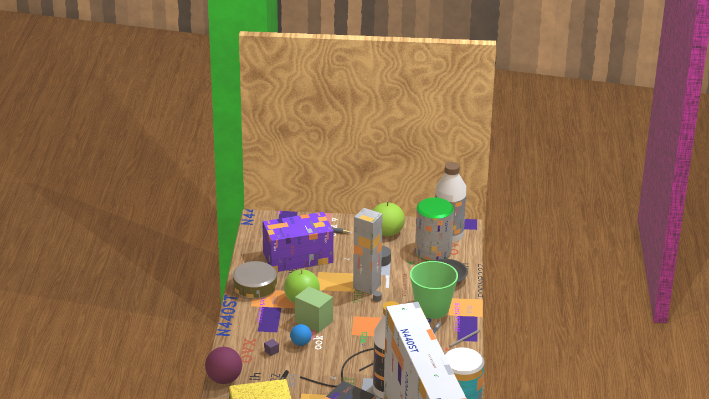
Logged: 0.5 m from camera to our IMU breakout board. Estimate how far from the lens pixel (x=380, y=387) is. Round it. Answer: The camera depth at pixel (x=380, y=387) is 2.9 m.
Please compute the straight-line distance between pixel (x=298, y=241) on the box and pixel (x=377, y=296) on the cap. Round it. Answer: In the real scene, pixel (x=298, y=241) on the box and pixel (x=377, y=296) on the cap are separated by 0.2 m, point to point.
